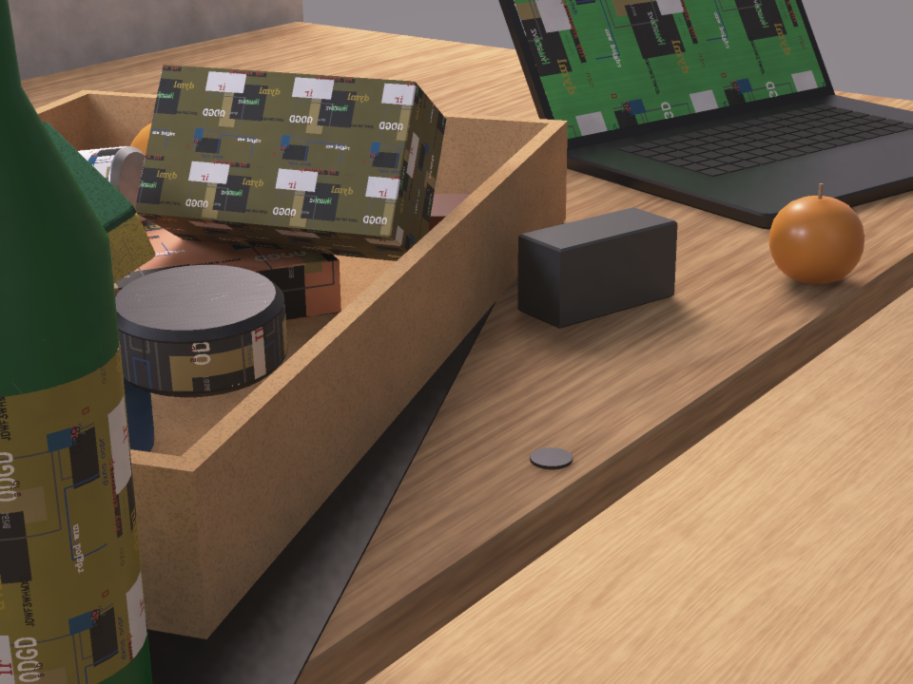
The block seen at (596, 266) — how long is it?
105 millimetres
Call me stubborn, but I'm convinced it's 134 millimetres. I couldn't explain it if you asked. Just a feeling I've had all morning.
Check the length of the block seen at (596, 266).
105 millimetres
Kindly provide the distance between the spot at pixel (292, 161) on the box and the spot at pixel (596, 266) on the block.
197 millimetres
